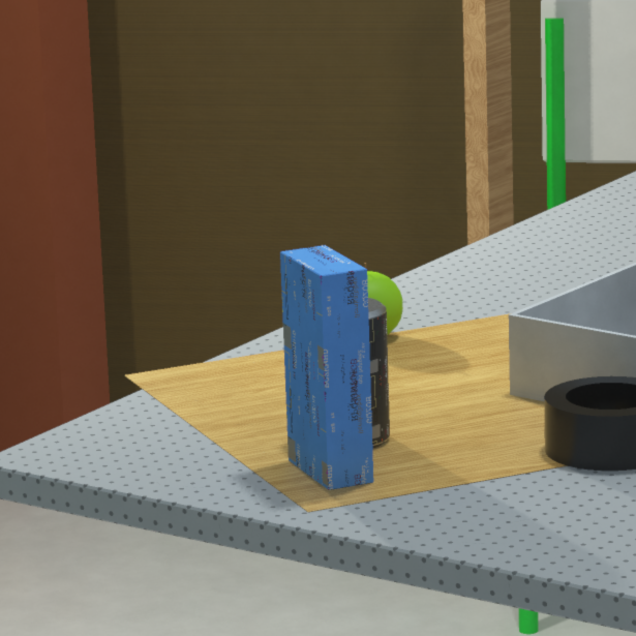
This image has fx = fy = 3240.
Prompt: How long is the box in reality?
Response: 0.7 feet

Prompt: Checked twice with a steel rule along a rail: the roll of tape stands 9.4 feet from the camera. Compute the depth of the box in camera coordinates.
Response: 9.3 feet

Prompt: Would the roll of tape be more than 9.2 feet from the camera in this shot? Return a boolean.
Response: True

